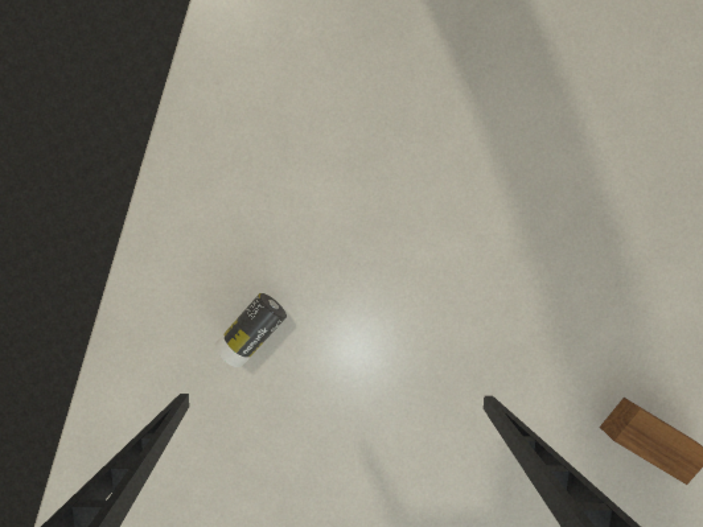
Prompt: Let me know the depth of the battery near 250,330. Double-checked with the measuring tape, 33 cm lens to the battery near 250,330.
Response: 33 cm.

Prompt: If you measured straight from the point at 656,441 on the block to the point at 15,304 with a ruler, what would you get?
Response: Roughly 139.1 cm.

